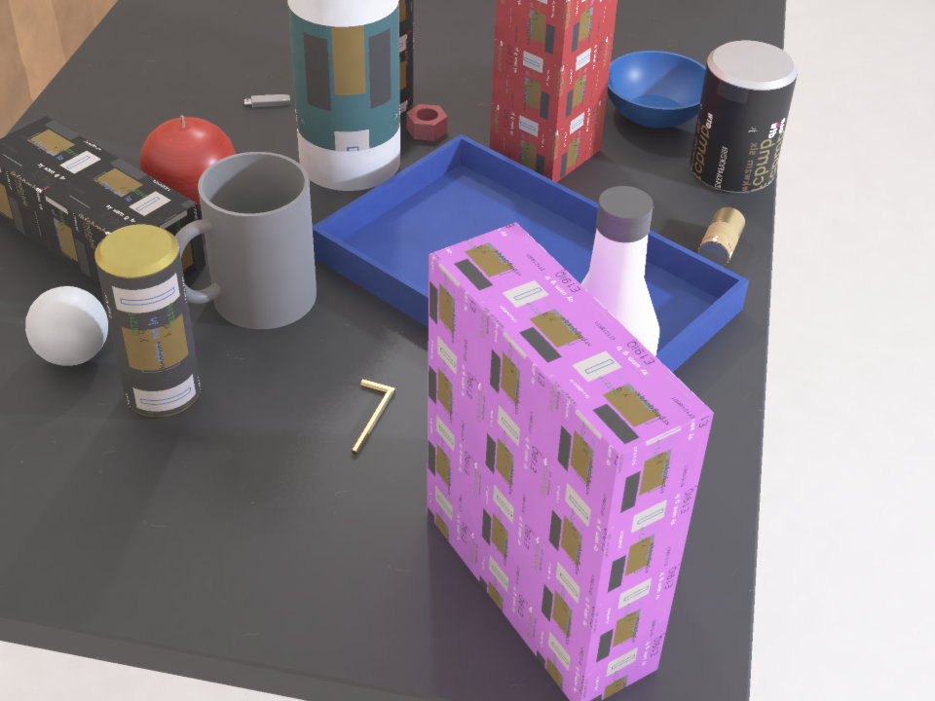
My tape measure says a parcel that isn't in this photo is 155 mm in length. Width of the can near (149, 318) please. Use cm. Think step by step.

Depth ≈ 86.8 cm
Edge pixels: (110, 328), (189, 312)
Apparent span = √((189 − 110)² + (328 − 312)²) = 81 px
Focal length ≈ 1320 px
Physical span = depth × apparent span / focal length = 86.8 × 81 / 1320 = 5.3 cm
